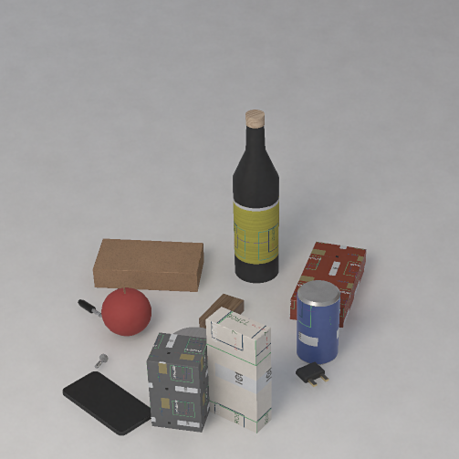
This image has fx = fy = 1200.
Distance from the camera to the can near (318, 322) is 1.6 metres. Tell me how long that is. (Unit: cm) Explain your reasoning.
Distance ≈ 160.0 cm (your figure)
Edge pixels: (318, 280), (318, 363)
Apparent span = 363 - 280 = 83 px
Real span = distance * apparent span / focal length = 160.0 * 83 / 1200 = 11.1 cm
